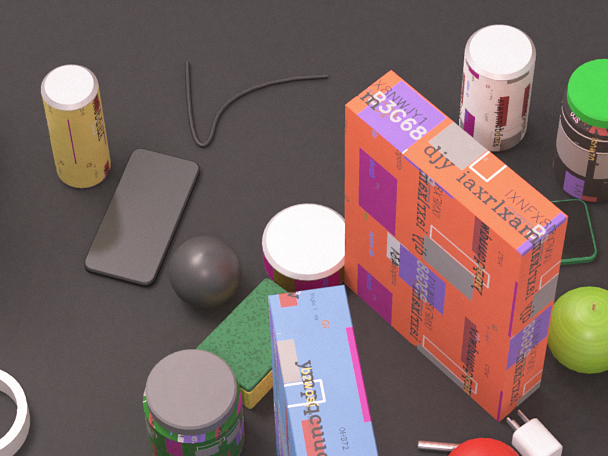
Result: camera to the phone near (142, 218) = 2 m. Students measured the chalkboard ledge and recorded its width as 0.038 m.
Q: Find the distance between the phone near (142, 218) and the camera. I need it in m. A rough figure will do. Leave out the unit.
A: 2
